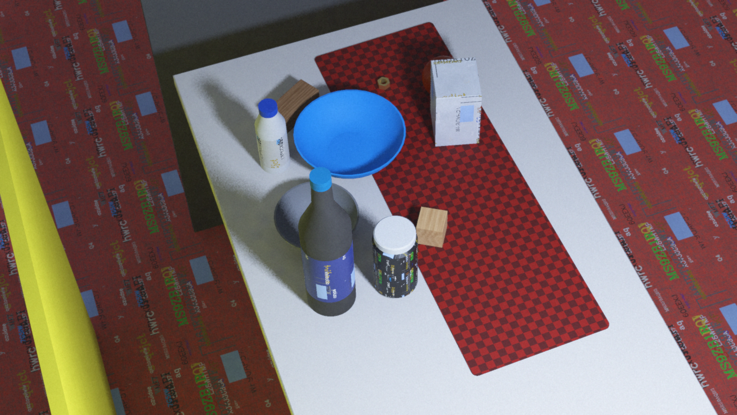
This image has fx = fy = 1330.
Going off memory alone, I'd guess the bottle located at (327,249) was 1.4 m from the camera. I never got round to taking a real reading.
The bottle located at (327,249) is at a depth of 1.9 m.
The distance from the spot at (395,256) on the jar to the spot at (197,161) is 1 m.
